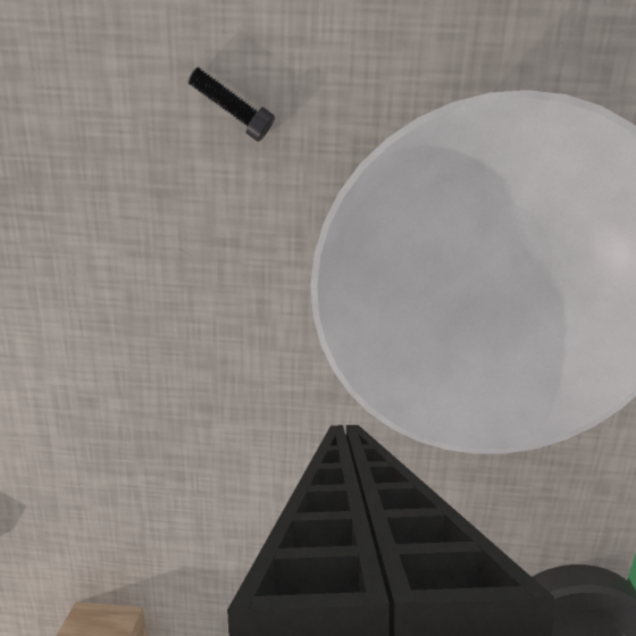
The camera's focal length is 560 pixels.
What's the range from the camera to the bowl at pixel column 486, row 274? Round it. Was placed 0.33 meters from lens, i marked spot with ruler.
0.33 meters
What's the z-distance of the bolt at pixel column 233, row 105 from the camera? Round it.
Around 0.3 meters
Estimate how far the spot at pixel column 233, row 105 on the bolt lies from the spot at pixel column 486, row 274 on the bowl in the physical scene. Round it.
Around 0.17 meters
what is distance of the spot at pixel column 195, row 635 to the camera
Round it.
Around 0.46 meters
